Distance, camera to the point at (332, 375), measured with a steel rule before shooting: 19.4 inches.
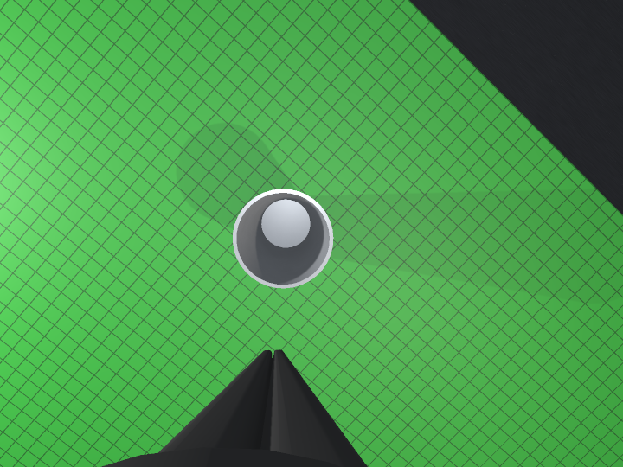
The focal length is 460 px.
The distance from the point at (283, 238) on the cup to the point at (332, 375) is 6.3 inches.
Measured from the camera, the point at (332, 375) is 19.4 inches away.
